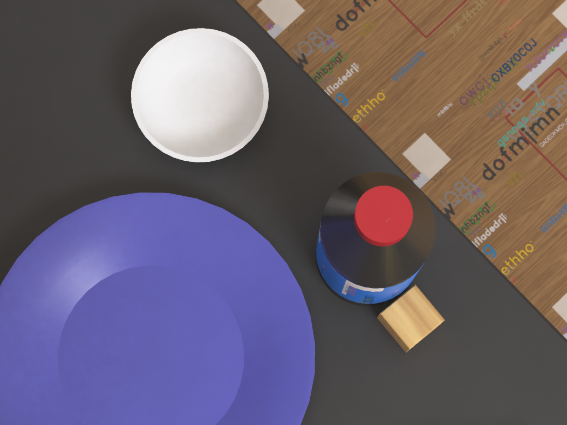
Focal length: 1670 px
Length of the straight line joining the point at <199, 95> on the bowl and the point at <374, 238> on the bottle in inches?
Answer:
roughly 8.2 inches
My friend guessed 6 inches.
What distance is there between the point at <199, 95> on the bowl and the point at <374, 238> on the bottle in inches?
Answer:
roughly 8.2 inches
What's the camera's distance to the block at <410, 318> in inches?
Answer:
roughly 38.6 inches
